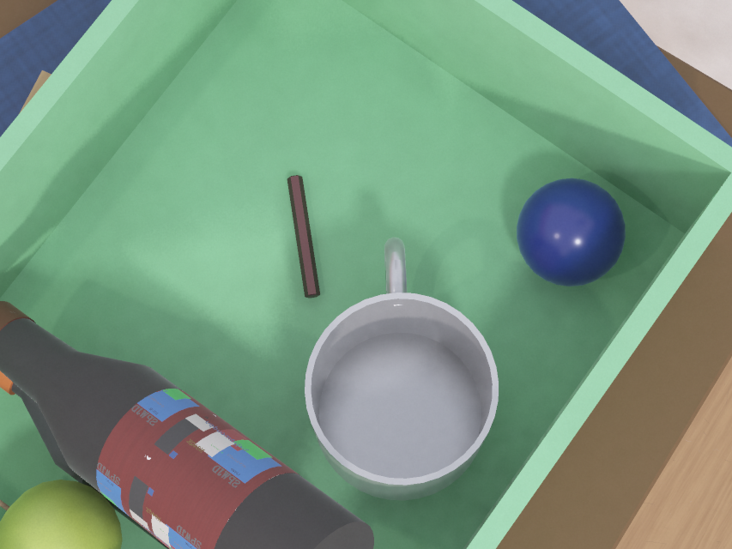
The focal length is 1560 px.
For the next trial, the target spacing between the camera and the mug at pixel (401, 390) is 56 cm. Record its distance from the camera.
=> 82.3 cm or so.
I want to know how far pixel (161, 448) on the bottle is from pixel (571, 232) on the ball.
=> 24.1 cm or so.
